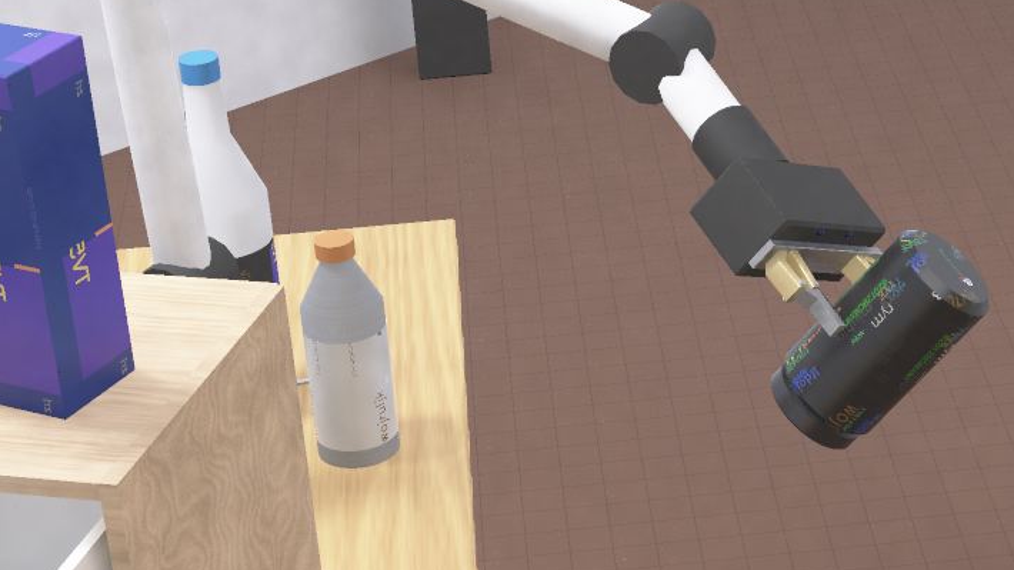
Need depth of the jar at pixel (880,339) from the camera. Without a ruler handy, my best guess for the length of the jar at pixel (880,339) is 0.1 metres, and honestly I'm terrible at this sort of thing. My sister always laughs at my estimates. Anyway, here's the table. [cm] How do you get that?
True size ≈ 15.1 cm
Opposite edges: (794, 425), (962, 255)
Size in the image = √((962 − 794)² + (425 − 255)²) = 239 px
Focal length ≈ 2880 px
Distance from the camera = focal length × true size ÷ size in the image = 2880 × 15.1 ÷ 239 = 182.0 cm
